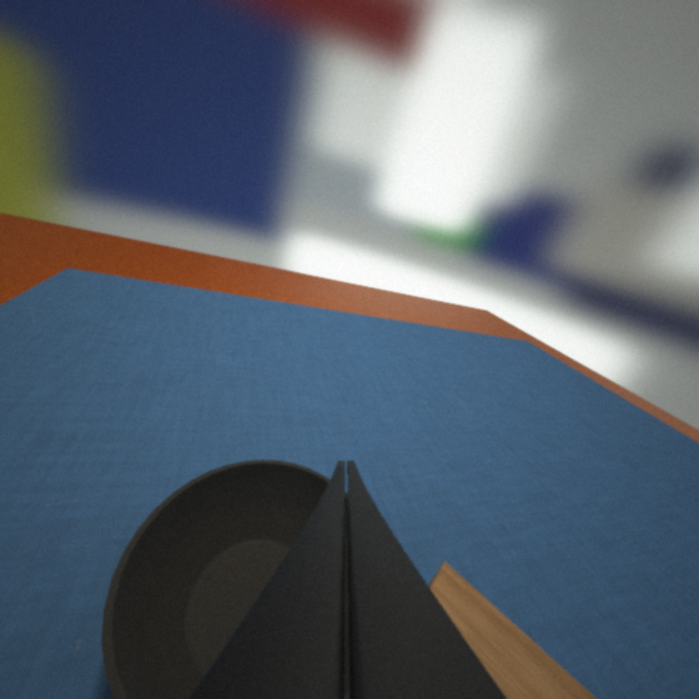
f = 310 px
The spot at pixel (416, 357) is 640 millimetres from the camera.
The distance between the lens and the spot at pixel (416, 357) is 640 millimetres.
